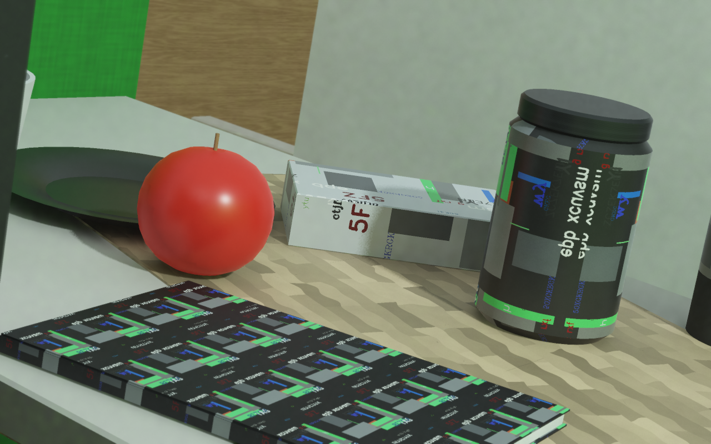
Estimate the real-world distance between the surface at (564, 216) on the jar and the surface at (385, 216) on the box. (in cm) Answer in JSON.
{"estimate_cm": 17}
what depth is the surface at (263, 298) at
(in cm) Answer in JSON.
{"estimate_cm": 103.6}
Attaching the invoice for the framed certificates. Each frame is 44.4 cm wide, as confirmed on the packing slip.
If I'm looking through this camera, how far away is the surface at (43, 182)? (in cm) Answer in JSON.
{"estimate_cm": 119.1}
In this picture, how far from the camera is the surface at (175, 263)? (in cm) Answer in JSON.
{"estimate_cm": 104}
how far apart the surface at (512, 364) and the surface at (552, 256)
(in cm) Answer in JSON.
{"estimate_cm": 7.5}
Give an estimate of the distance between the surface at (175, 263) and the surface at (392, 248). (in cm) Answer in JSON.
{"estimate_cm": 18.2}
